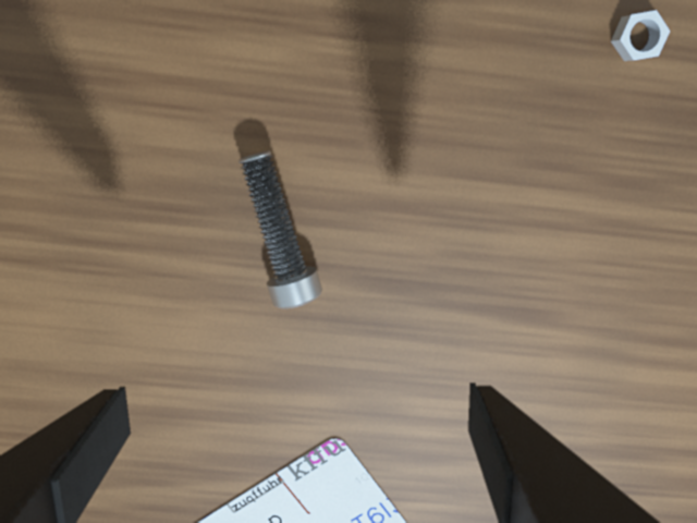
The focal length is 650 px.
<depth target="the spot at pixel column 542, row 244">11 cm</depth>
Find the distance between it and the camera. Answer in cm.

Depth: 11cm.

